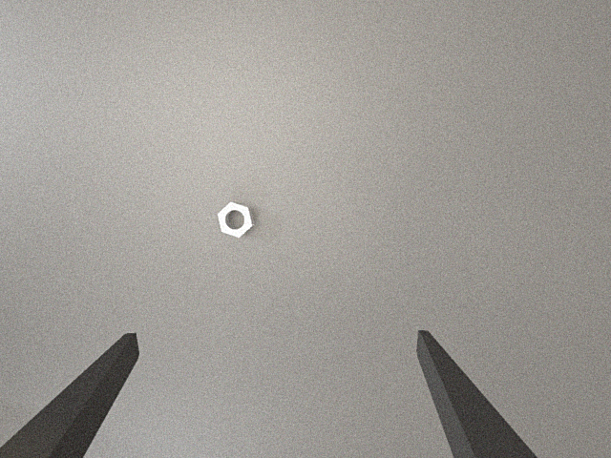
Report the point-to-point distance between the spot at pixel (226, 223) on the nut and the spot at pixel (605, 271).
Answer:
19.8 cm
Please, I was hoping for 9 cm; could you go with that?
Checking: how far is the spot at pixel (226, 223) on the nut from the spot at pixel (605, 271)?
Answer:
19.8 cm
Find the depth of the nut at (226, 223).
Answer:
23.7 cm
